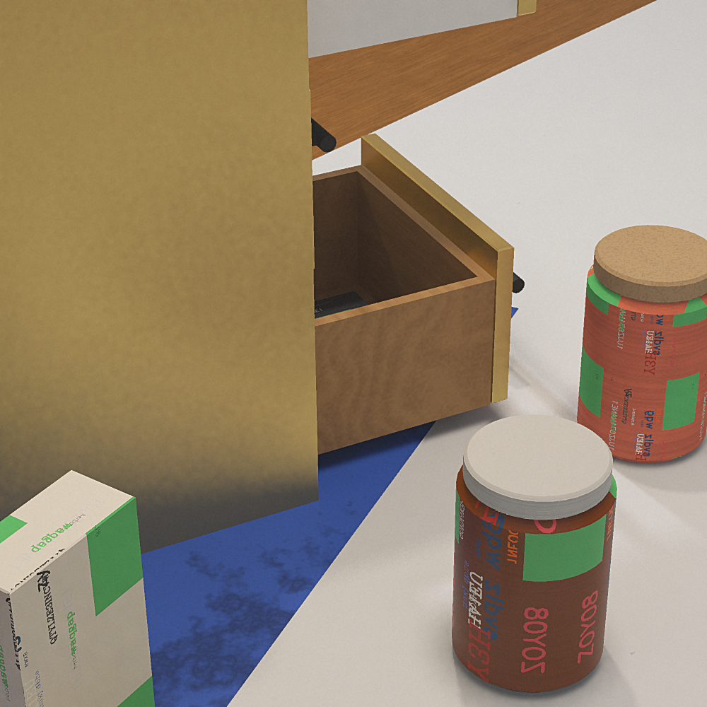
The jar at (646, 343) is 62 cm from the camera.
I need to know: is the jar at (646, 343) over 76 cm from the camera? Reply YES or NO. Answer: NO
